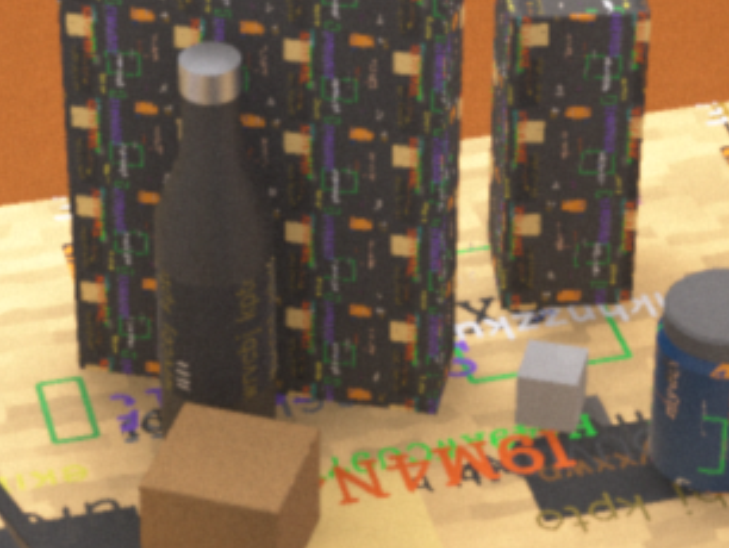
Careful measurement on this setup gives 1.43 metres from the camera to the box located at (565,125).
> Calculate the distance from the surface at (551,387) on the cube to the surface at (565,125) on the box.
0.12 metres.
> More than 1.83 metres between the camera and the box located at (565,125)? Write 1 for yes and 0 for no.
0
